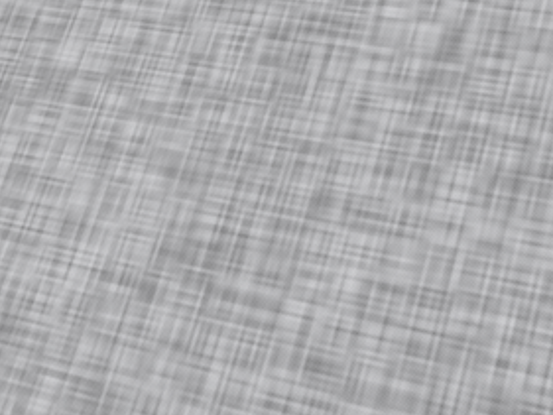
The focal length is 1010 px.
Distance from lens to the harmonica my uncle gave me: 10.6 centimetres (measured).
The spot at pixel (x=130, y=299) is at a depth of 34.3 centimetres.
